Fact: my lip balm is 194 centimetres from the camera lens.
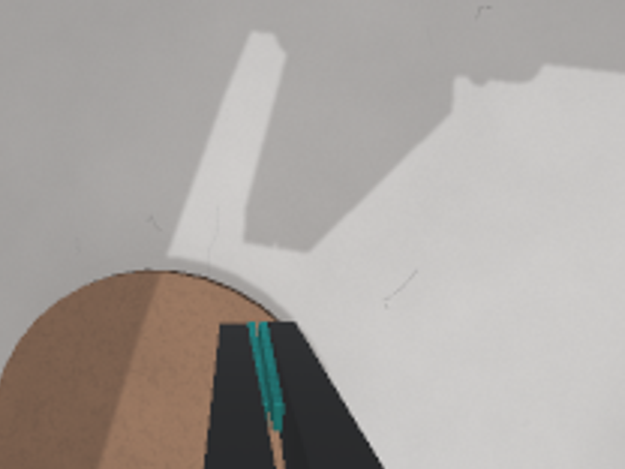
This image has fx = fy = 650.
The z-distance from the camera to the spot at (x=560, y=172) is 16 centimetres.
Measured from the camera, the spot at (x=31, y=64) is 16 centimetres away.
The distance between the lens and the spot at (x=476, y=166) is 16 centimetres.
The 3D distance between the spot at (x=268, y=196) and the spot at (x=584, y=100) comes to 7 centimetres.
